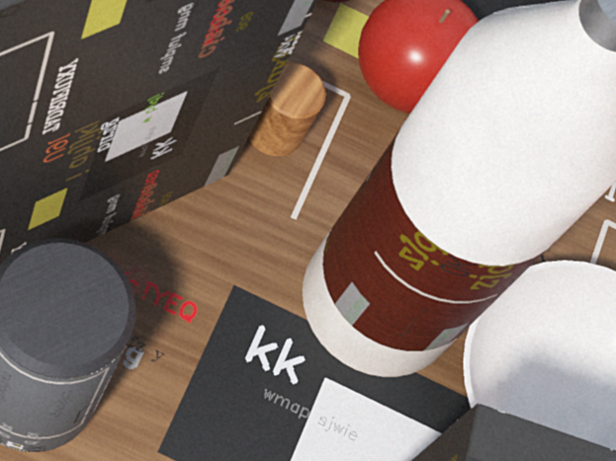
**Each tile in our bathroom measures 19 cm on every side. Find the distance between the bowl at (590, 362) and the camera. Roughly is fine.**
about 91 cm

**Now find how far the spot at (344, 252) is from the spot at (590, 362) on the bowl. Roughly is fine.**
about 18 cm

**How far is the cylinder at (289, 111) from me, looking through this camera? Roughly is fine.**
about 87 cm

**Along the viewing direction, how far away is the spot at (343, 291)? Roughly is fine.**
about 83 cm

